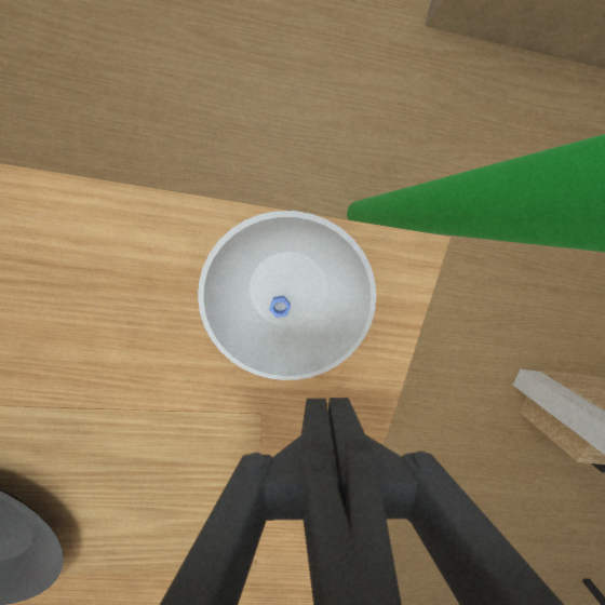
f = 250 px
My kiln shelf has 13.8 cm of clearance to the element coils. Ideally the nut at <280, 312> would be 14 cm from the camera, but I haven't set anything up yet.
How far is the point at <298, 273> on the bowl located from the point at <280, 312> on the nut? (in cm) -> about 2.9 cm
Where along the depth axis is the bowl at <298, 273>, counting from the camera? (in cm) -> about 17.1 cm
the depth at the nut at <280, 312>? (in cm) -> about 17.4 cm
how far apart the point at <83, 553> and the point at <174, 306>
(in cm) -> about 29 cm
